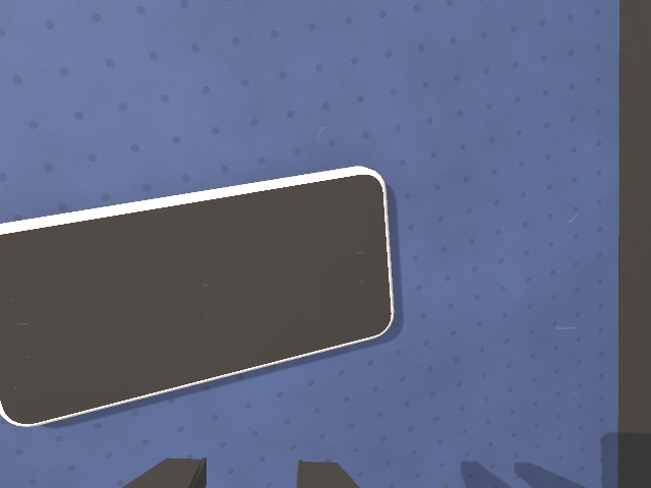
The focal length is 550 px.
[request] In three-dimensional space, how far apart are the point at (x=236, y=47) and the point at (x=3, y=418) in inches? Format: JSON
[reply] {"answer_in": 6}
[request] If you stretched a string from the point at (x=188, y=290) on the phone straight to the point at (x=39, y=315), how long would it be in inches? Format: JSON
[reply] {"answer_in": 1.9}
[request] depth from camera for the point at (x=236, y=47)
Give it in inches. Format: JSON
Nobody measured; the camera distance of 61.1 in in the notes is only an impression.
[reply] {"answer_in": 7.3}
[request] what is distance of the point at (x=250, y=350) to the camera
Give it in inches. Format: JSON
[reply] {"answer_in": 8.1}
